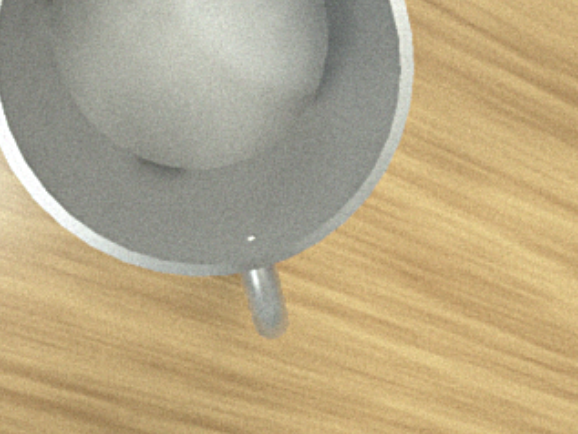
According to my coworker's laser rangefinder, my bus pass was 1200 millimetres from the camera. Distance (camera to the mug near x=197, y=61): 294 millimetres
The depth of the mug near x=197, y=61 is 294 millimetres.
